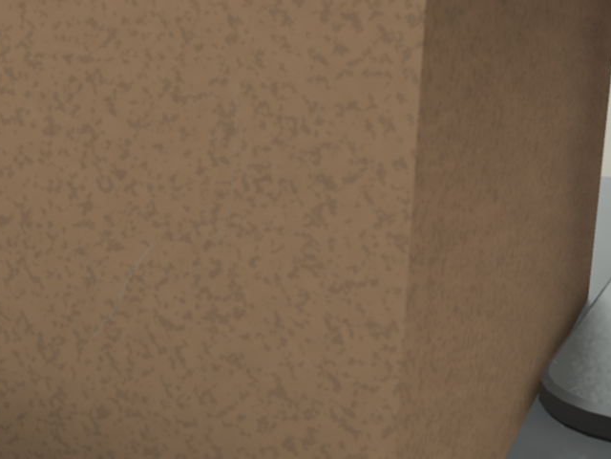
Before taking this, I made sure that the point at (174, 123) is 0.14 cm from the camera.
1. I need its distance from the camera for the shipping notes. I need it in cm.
About 19.5 cm, going by the photo. Is 0.14 cm a typo?
